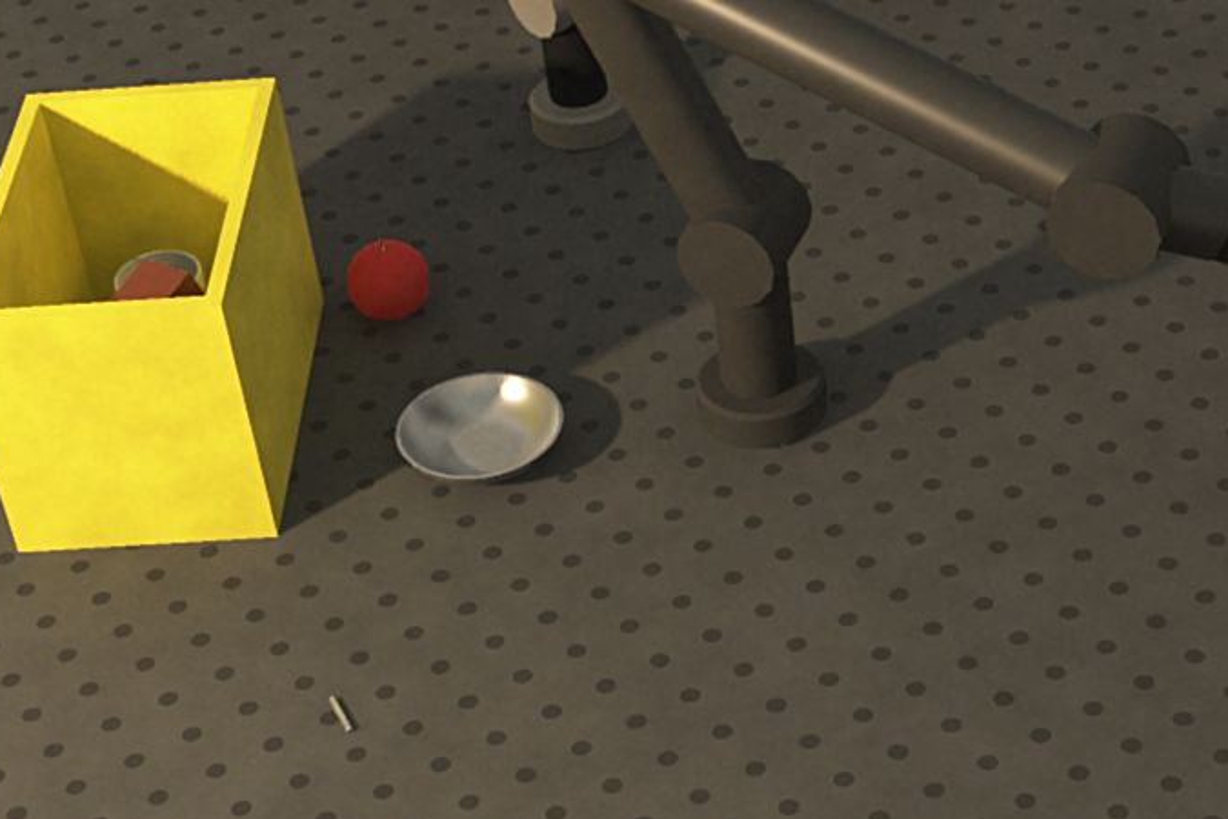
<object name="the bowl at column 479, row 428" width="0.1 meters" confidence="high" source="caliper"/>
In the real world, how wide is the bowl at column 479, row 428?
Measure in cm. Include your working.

Real size = 10.0 cm (your figure)
No estimate is needed, so the answer is 10.0 cm.
